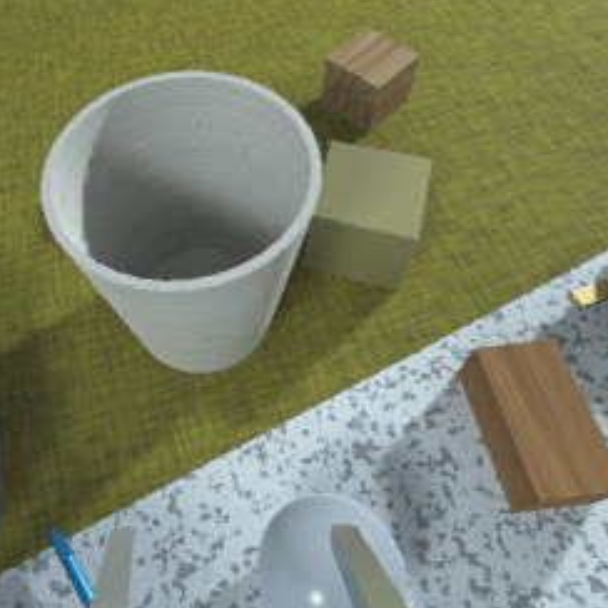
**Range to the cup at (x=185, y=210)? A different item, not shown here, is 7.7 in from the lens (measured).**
9.3 in

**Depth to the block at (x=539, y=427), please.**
8.6 in

